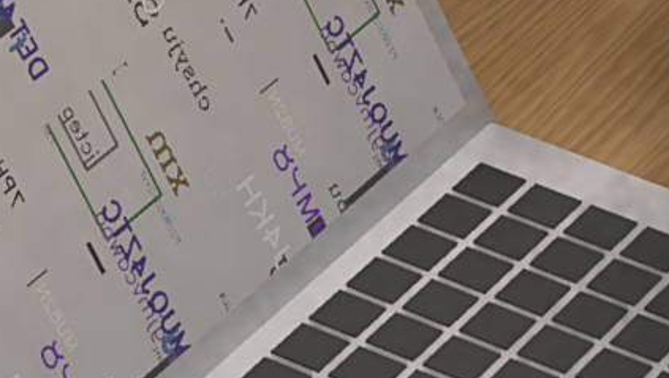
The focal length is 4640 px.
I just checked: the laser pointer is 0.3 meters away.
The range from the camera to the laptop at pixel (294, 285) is 1.3 meters.
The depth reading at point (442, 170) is 1.4 meters.
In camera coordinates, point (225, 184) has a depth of 1.3 meters.
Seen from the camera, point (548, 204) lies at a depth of 1.4 meters.
